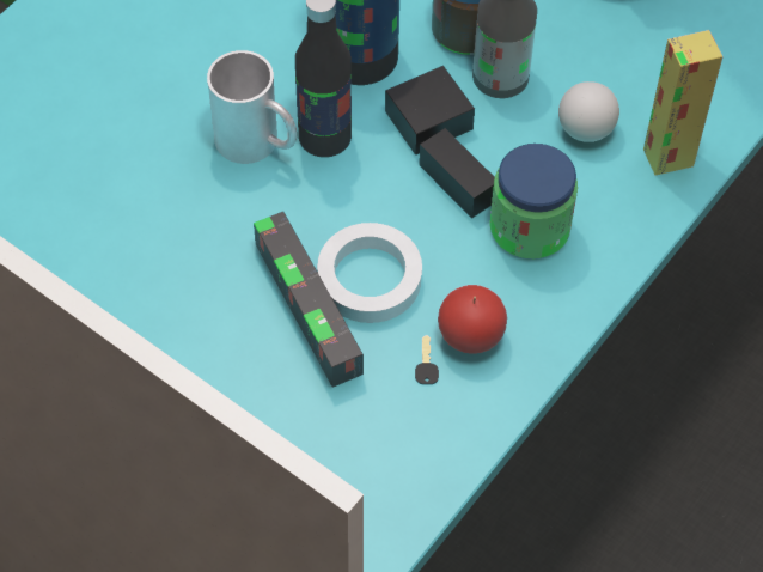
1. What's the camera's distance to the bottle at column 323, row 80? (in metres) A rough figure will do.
1.9 meters
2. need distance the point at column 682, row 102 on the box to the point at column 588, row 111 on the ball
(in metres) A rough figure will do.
0.1 meters
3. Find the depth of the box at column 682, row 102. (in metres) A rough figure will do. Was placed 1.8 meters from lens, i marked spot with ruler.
1.8 meters
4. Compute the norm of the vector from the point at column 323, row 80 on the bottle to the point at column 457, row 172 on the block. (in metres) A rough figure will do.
0.2 meters
